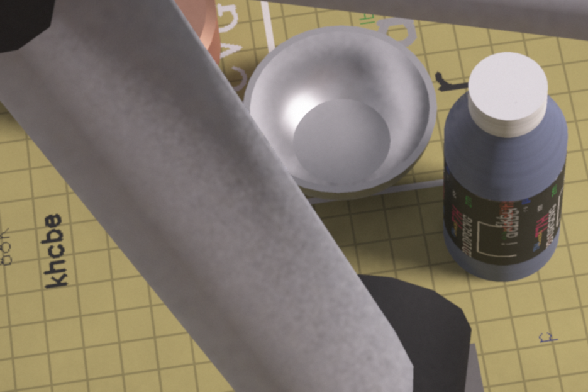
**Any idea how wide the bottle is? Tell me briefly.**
The bottle measures 47 millimetres across.

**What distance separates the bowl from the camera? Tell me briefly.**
Relative to the camera, the bowl sits at a depth of 1133 millimetres.

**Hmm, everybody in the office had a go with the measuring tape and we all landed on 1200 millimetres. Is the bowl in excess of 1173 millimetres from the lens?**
yes

